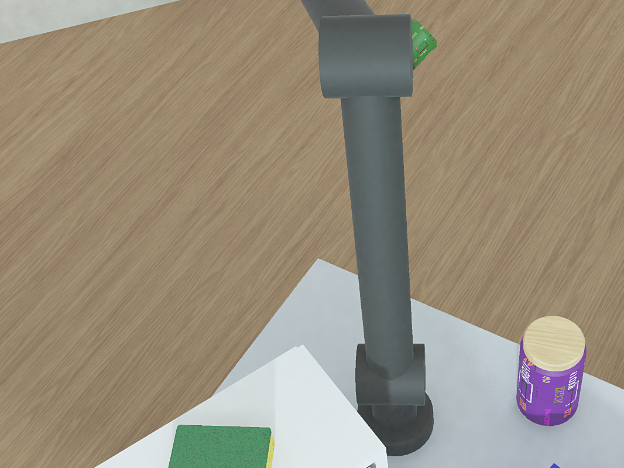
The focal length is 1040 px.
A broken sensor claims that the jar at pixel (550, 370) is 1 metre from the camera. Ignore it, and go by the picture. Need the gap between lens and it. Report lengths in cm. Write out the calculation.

Real span ≈ 8.2 cm
Edges: (518, 368), (582, 373)
Span in pixels = sqrt((582 - 518)^2 + (373 - 368)^2) = 64 px
Distance from the camera = focal length * real span / span in pixels = 1040 * 8.2 / 64 = 133.2 cm
